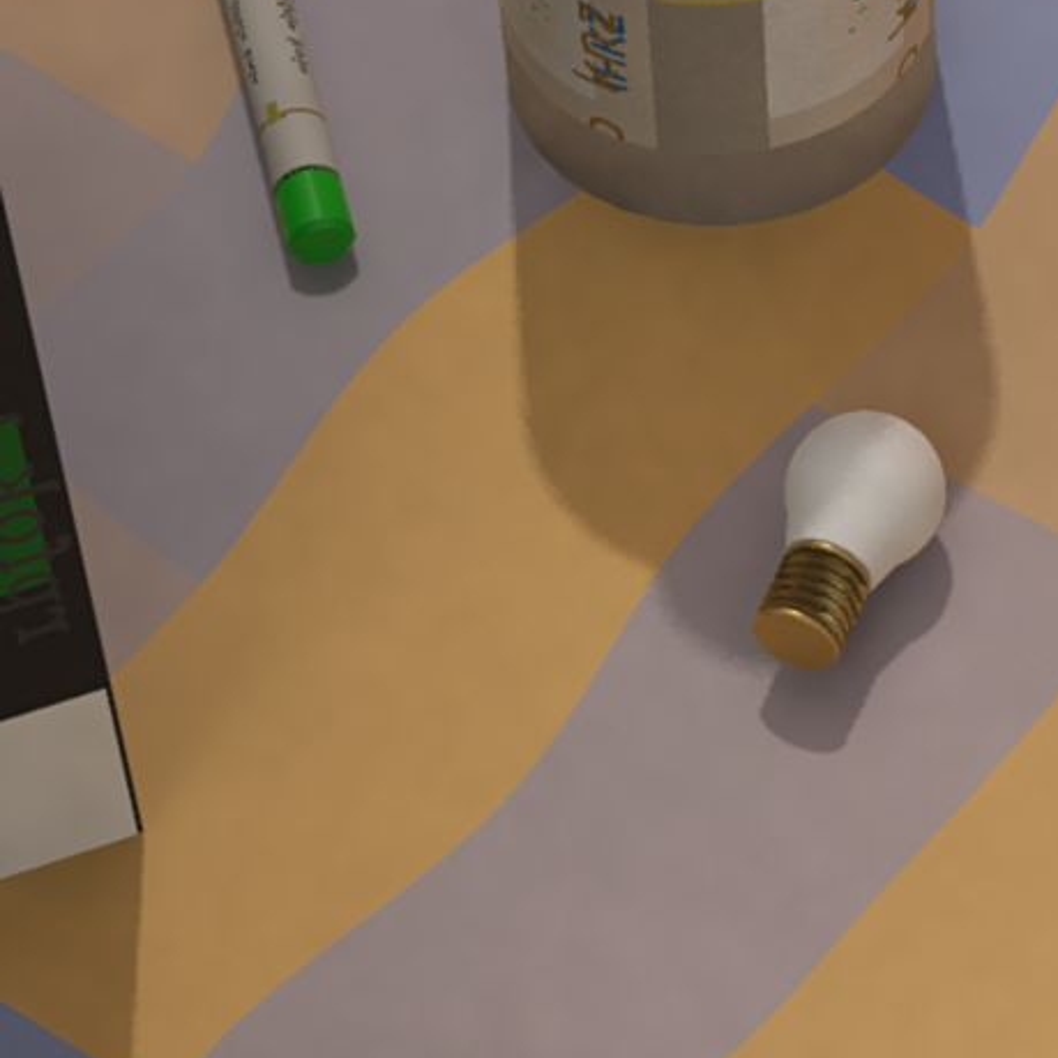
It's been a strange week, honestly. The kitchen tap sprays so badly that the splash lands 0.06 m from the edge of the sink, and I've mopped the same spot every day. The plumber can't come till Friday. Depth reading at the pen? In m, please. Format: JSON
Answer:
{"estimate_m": 0.75}
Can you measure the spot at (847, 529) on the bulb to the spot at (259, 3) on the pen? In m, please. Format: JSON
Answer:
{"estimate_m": 0.13}
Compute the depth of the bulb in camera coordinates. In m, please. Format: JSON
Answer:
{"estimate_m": 0.69}
